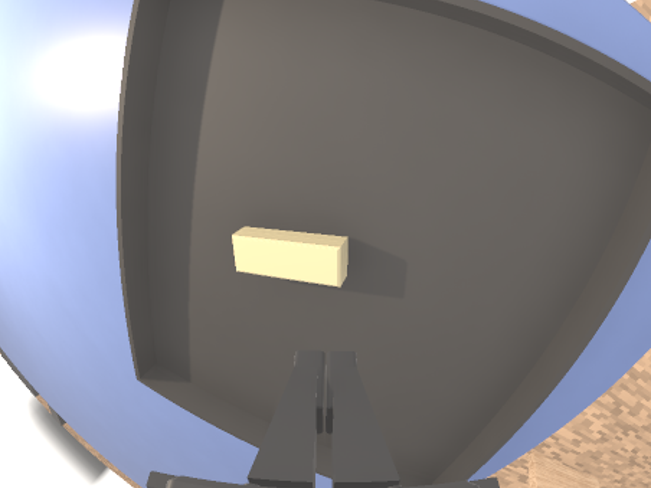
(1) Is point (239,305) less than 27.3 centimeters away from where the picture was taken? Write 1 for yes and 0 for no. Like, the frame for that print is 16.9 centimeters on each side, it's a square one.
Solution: 1
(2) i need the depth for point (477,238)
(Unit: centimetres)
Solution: About 16.5 centimeters
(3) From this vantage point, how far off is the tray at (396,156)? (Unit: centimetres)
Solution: About 16.3 centimeters
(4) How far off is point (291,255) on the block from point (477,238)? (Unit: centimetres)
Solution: About 9.5 centimeters
